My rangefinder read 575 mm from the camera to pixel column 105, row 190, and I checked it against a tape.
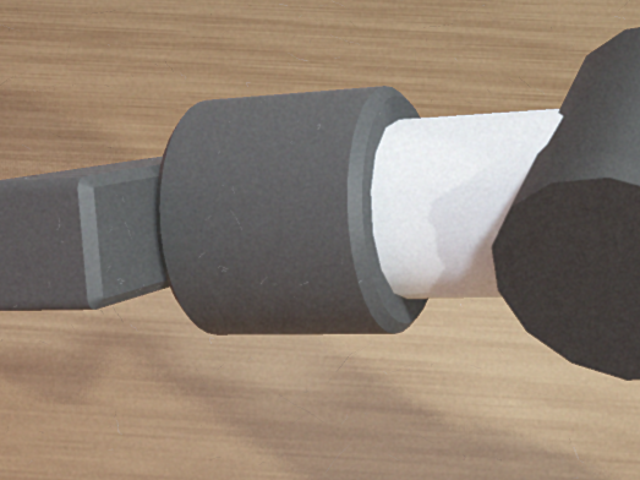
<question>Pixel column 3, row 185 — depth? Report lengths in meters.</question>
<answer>That's 0.579 m.</answer>
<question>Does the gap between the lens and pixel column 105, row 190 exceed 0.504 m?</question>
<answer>Yes.</answer>
